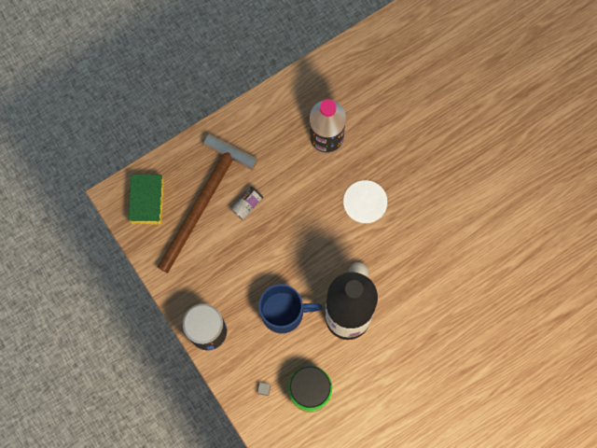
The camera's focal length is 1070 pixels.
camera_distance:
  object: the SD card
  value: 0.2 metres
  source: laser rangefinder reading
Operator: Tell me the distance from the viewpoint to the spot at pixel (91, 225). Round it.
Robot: 2.8 metres
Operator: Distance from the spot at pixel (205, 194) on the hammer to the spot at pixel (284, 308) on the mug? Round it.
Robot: 0.3 metres
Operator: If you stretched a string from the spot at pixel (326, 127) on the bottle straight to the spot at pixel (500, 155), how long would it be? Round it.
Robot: 0.4 metres
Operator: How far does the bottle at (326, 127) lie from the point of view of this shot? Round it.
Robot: 2 metres
